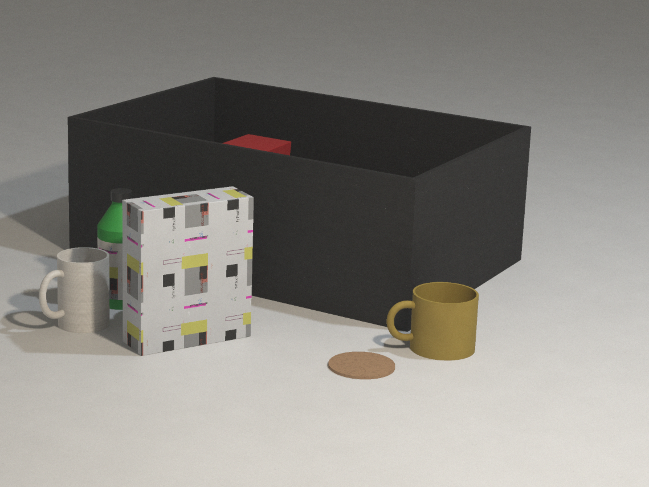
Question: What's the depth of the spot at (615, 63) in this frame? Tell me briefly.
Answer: Roughly 13.7 ft.

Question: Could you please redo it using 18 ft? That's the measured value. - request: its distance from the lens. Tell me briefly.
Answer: I'll go with the given 18 ft.

